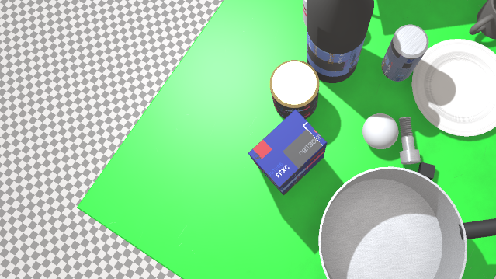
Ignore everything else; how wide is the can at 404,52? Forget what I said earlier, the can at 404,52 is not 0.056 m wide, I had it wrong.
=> around 0.05 m
